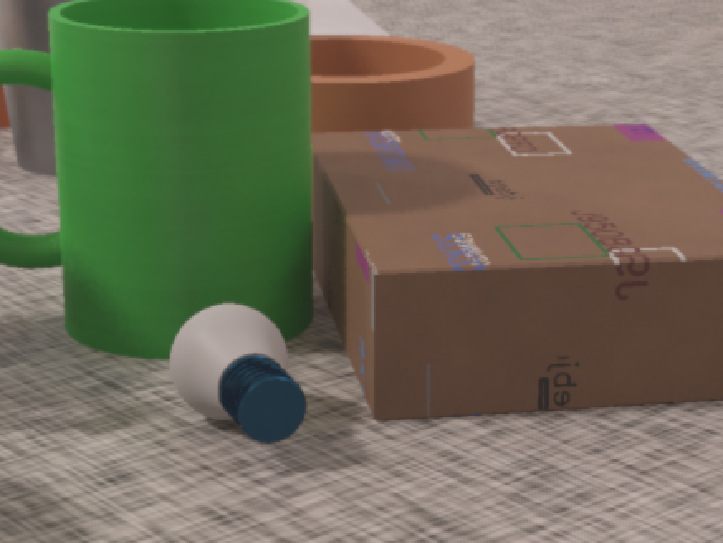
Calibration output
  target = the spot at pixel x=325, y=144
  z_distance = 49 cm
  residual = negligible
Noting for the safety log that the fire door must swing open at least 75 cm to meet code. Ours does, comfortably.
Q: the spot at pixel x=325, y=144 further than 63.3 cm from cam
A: No.
